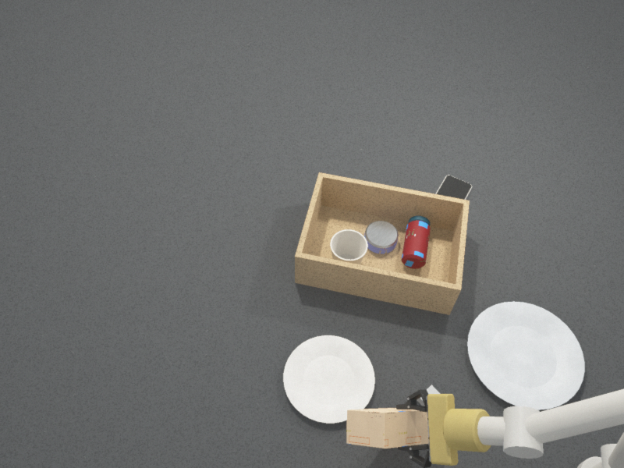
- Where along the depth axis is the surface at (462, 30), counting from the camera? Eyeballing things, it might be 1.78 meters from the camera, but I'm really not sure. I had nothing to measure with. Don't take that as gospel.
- ~2.06 meters
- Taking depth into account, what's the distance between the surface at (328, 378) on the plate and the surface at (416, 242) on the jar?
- ~0.4 meters
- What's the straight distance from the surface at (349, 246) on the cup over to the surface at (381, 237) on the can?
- ~0.09 meters
